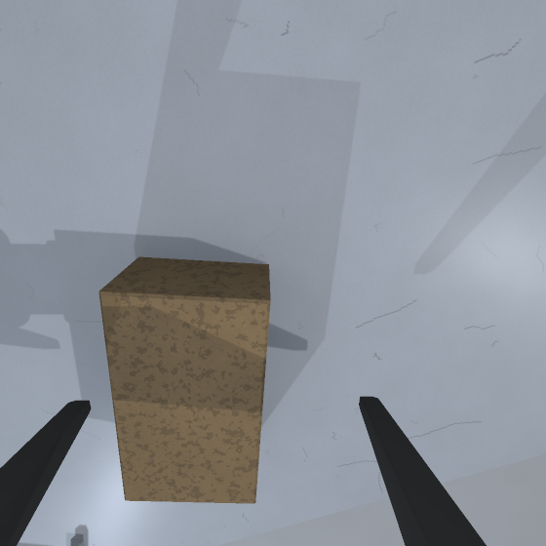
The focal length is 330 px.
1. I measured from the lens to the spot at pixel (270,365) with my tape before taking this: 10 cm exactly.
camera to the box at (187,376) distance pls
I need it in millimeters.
The box at (187,376) is at a depth of 72 millimeters.
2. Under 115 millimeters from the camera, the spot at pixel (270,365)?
yes
